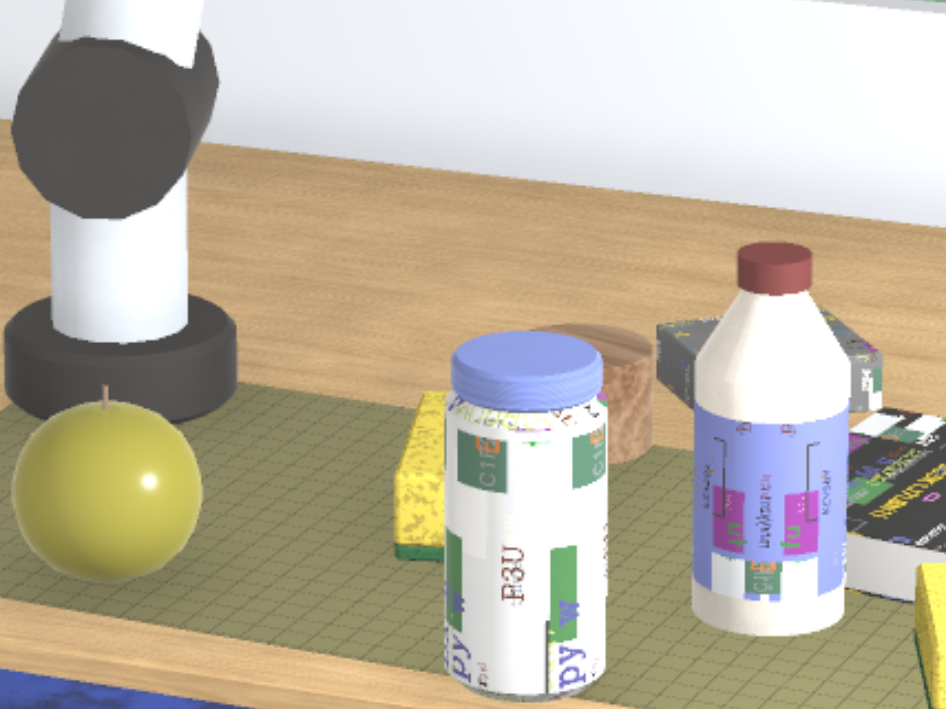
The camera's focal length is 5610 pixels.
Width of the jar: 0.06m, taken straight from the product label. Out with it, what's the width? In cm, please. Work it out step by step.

Physical size = 6.0 cm (your figure)
Answer: 6.0 cm
